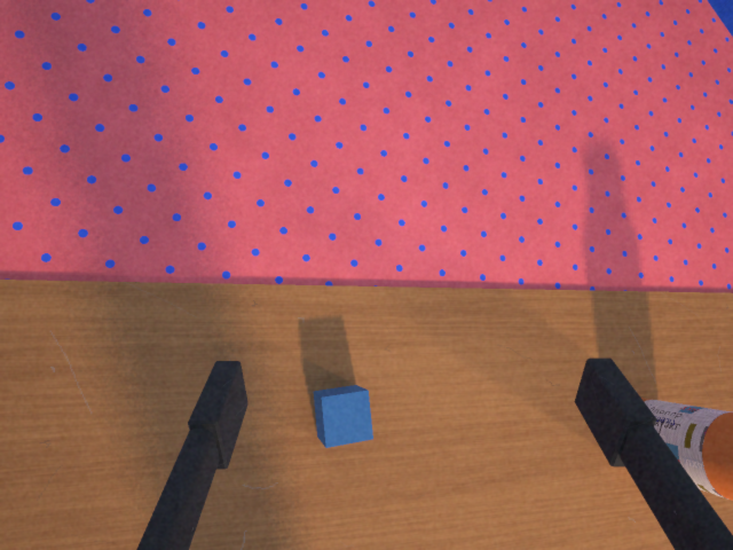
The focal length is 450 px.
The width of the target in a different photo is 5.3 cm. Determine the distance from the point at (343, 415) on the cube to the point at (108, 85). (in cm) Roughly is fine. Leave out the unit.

22

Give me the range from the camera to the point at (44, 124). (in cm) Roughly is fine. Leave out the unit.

23

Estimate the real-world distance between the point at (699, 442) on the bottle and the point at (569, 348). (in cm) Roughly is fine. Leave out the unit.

8

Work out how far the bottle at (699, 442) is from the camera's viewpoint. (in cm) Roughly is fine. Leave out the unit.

24

